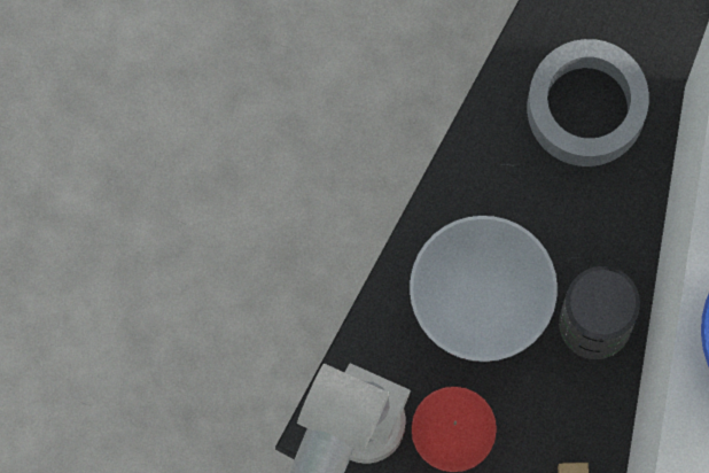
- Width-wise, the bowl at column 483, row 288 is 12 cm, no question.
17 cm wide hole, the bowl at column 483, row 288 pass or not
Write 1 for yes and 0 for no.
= 1
